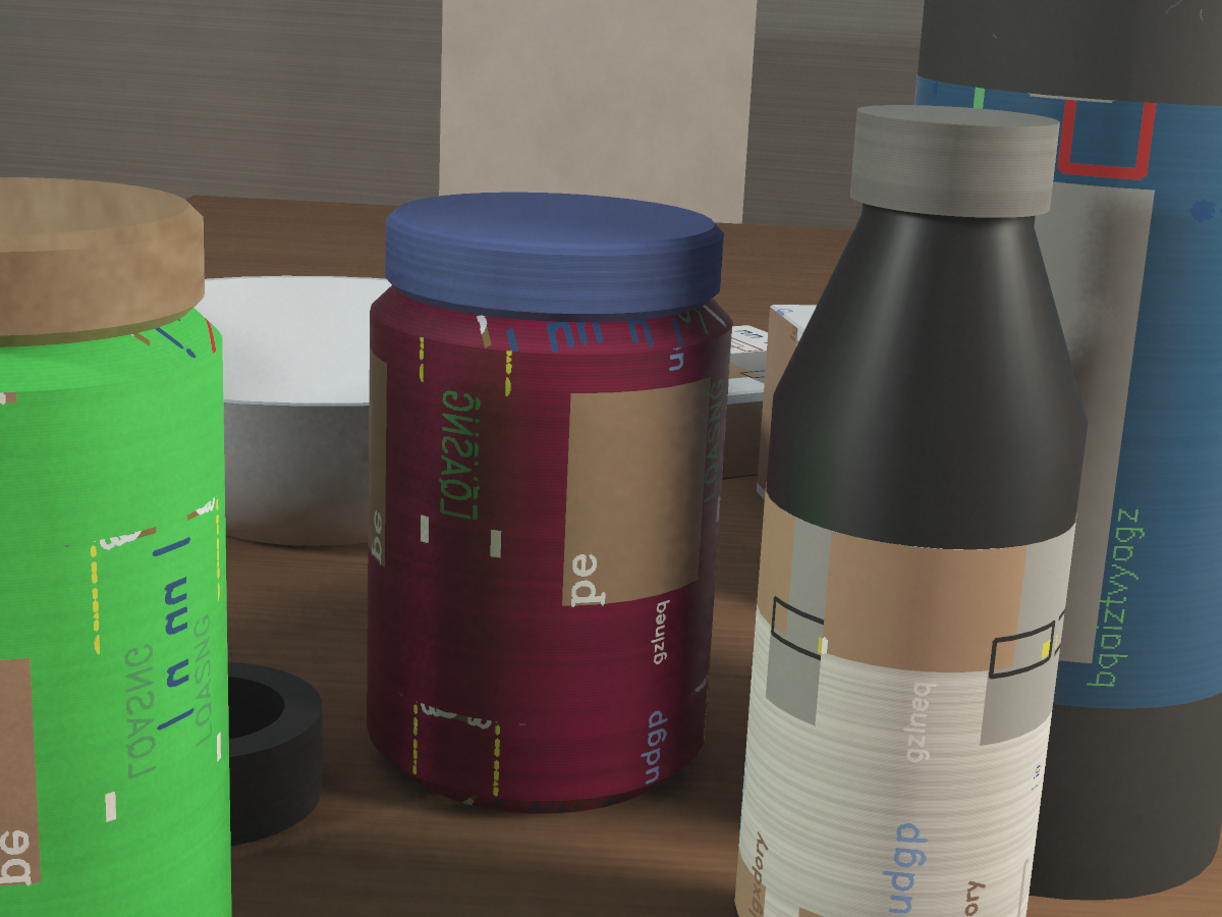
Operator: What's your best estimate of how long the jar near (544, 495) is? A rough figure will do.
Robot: Approx. 13 centimeters
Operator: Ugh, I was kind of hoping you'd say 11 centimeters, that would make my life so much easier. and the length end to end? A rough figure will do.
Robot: Approx. 13 centimeters
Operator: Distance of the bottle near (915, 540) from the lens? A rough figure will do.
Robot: Approx. 26 centimeters
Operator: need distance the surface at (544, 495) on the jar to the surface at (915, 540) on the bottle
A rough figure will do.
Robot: Approx. 10 centimeters
